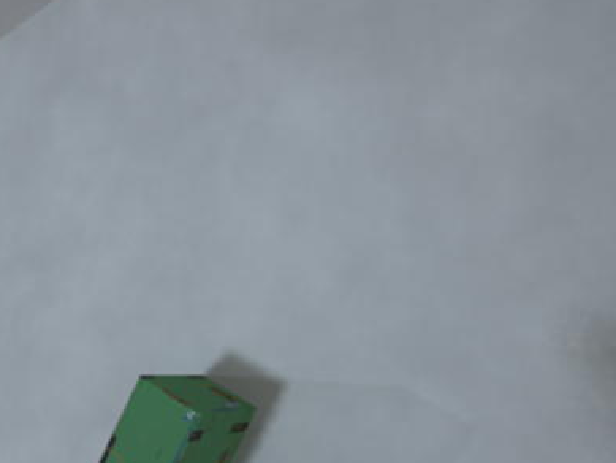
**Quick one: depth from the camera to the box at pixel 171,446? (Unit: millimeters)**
292 mm

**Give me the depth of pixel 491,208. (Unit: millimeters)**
341 mm

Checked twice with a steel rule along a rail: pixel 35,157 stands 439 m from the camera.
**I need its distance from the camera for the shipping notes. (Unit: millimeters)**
I think there's been a mix-up: it looks like 439 mm, not 439 m.

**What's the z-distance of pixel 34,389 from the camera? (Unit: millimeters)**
403 mm

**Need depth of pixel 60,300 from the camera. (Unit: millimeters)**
410 mm

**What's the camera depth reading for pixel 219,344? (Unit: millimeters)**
370 mm

